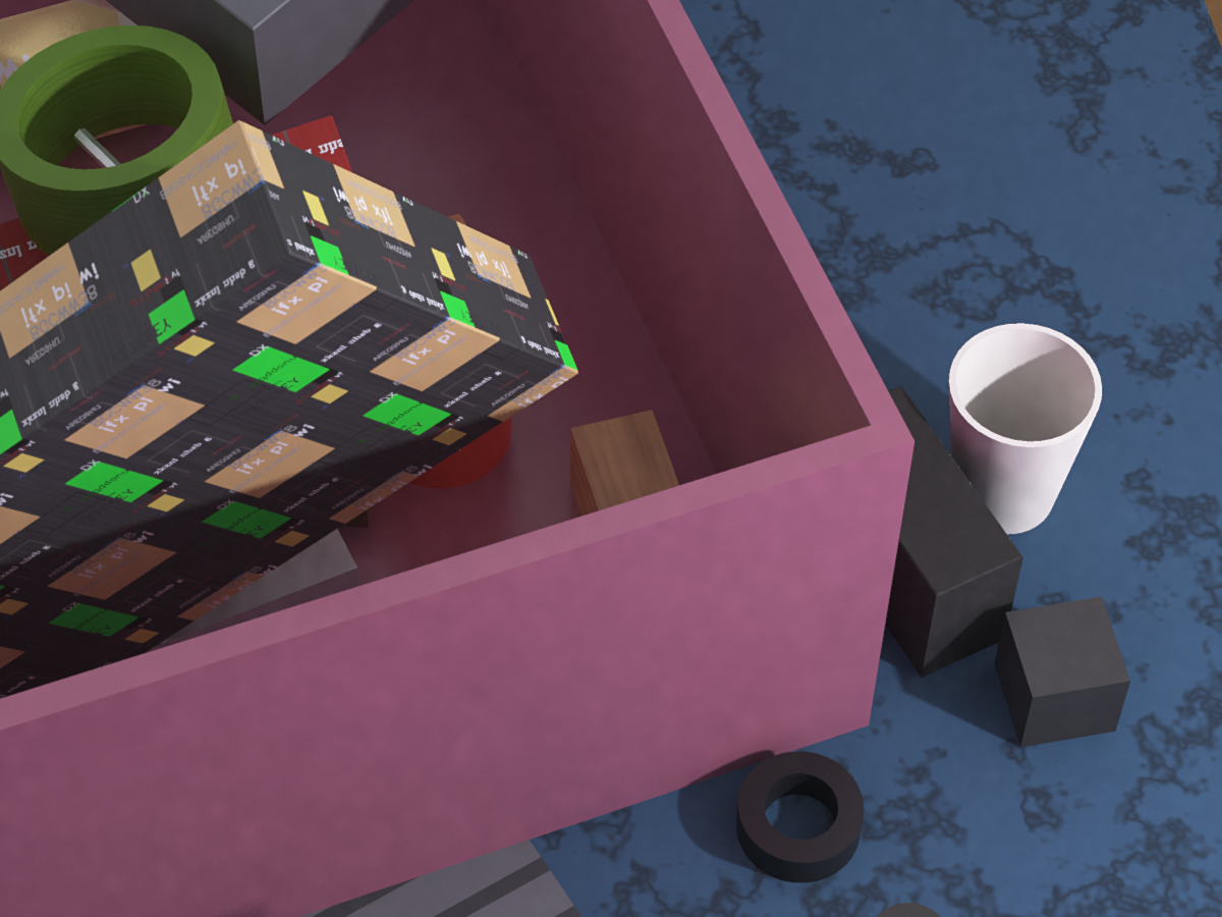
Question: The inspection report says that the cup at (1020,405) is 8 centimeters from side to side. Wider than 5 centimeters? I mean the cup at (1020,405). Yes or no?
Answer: Yes

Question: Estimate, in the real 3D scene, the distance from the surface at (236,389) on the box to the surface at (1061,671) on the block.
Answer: 50.4 centimeters

